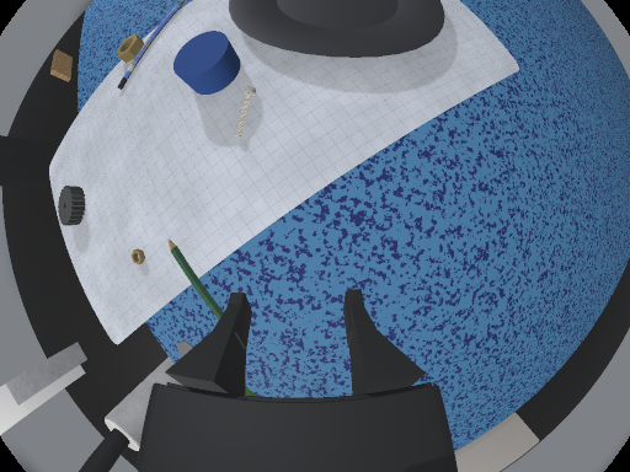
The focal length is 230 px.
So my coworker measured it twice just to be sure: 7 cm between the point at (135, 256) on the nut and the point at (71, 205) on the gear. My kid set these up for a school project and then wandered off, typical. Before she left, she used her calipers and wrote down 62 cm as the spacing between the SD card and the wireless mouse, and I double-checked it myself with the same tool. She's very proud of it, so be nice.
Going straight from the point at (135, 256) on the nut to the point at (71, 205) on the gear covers 7 cm.
